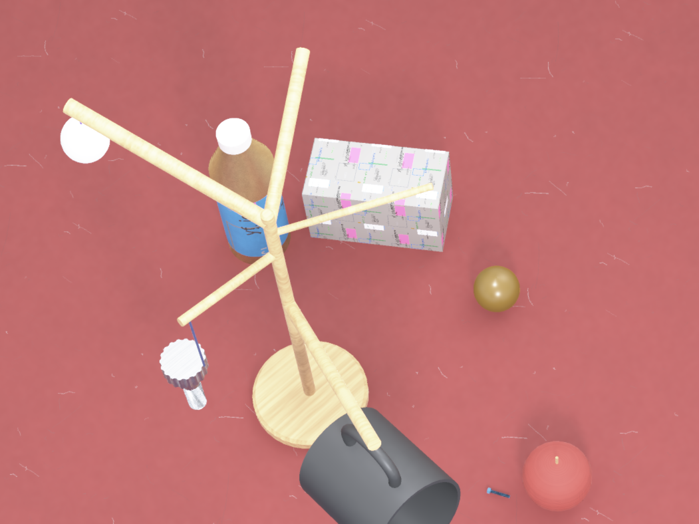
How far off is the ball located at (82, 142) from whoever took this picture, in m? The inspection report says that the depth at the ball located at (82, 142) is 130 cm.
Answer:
1.3 m
